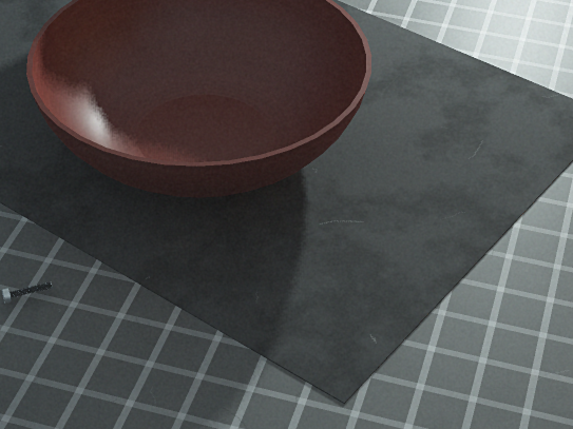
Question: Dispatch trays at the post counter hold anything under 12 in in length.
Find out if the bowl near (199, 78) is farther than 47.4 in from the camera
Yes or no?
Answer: No.

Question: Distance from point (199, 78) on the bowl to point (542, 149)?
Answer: 8.4 in.

